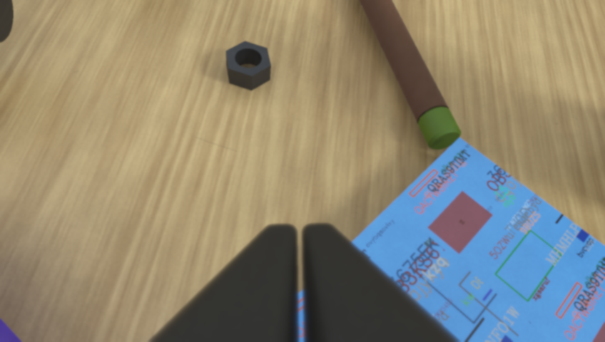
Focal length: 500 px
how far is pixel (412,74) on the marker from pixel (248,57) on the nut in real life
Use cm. ~6.4 centimeters
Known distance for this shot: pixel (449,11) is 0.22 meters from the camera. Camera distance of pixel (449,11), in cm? That's 22 centimeters.
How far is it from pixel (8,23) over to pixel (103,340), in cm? I get 11.2 centimeters.
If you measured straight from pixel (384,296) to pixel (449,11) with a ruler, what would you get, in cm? 18.3 centimeters
